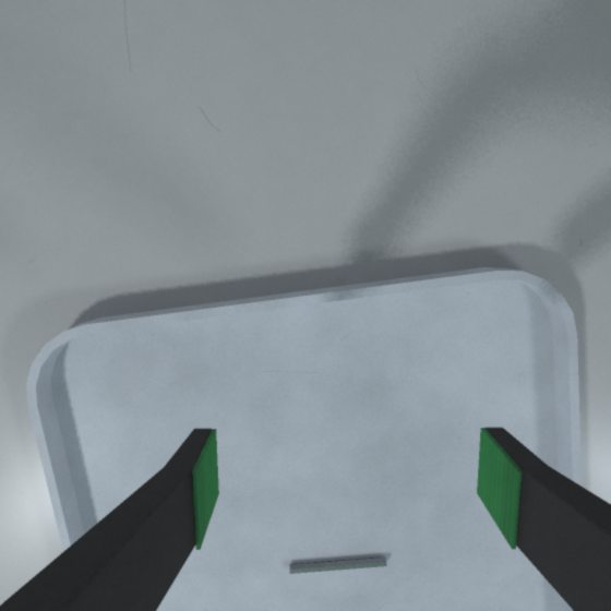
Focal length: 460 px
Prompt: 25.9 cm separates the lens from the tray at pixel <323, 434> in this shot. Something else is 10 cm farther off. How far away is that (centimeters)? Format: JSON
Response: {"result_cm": 35.9}

